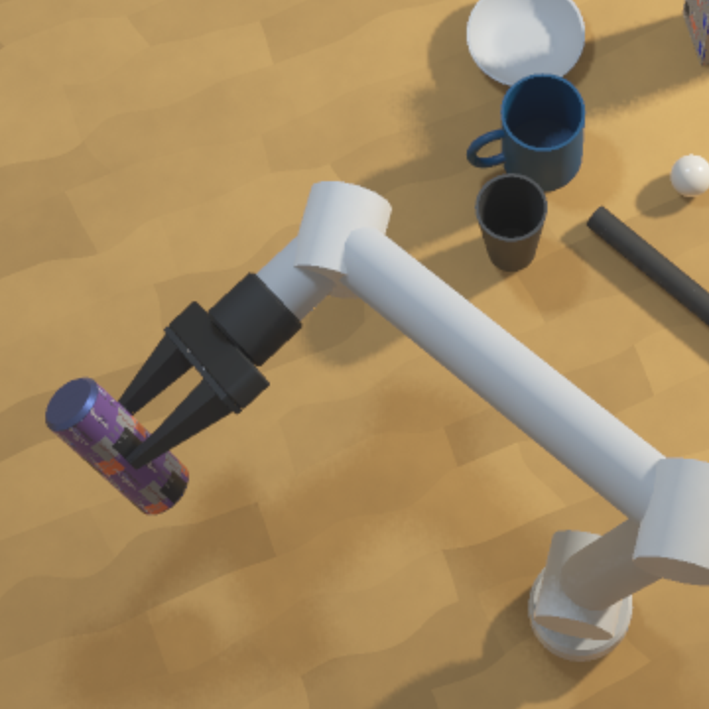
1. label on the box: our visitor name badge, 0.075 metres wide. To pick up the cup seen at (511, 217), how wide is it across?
~0.06 metres
